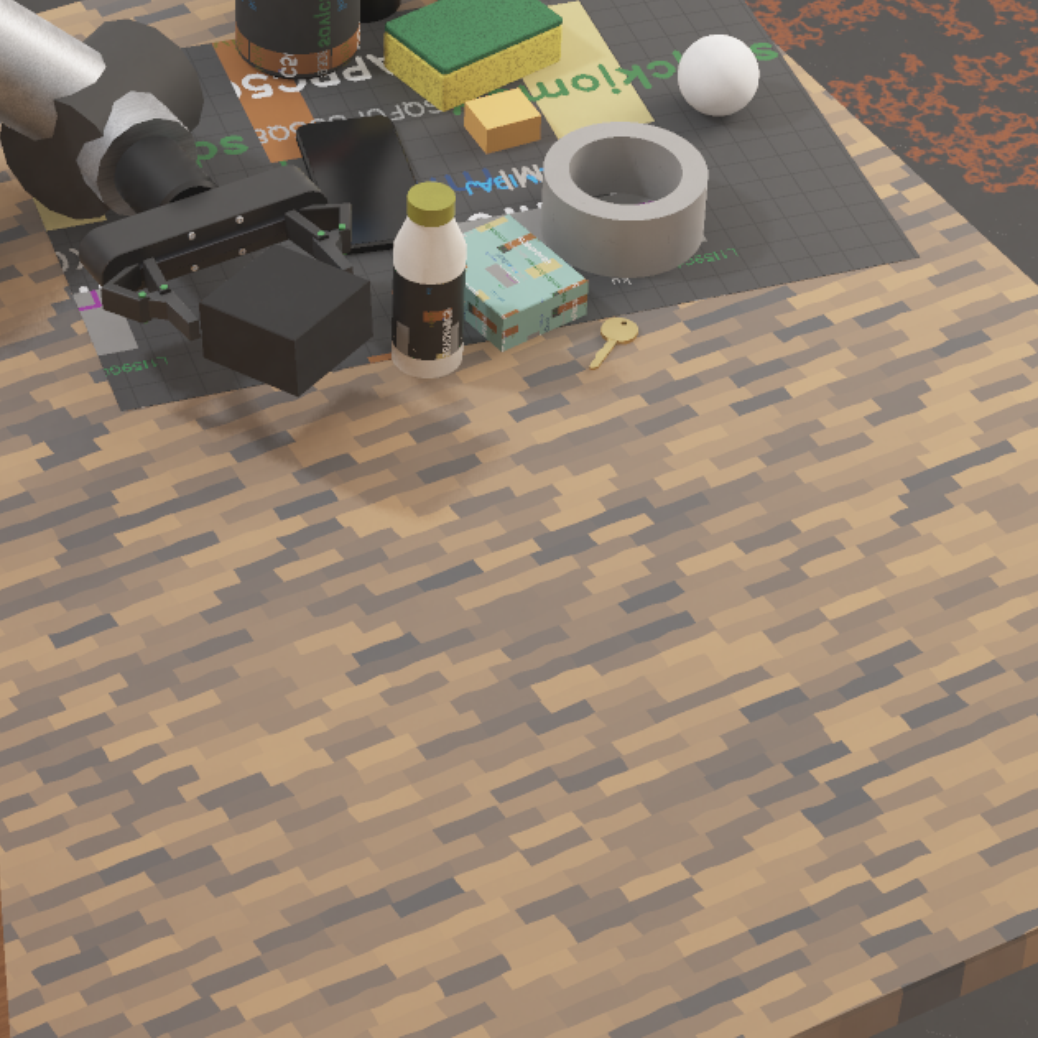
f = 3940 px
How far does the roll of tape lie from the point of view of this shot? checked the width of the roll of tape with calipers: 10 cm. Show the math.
Real span ≈ 10.0 cm (given)
Edges: (542, 199), (704, 199)
Span in the image = 704 - 542 = 162 px
Distance = focal length × real span / span in the image = 3940 × 10.0 / 162 = 243.2 cm
